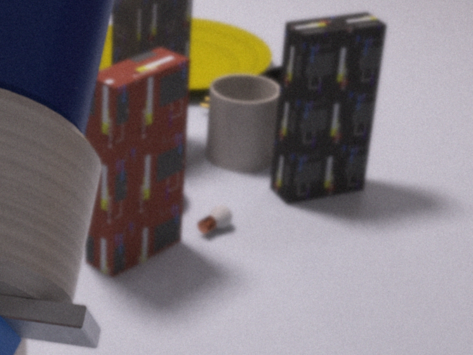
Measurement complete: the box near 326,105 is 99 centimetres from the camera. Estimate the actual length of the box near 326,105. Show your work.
Distance = 99.0 cm, as given
Endpoints: (319, 198), (336, 15)
Size in the image = √((336 − 319)² + (198 − 15)²) = 184 px
Focal length ≈ 1120 px
True size = distance × size in the image / focal length = 99.0 × 184 / 1120 = 16.3 cm
